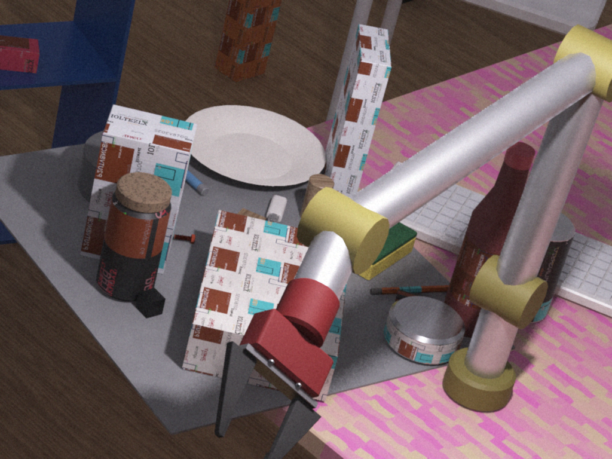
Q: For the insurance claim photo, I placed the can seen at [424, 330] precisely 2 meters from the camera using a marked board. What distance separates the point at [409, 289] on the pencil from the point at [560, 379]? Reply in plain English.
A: I get 0.19 meters.
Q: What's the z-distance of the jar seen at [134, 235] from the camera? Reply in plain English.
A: 1.94 meters.
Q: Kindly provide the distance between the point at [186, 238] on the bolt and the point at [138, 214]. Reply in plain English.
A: Straight line: 0.17 meters.
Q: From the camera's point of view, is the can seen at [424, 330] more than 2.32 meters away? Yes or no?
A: no
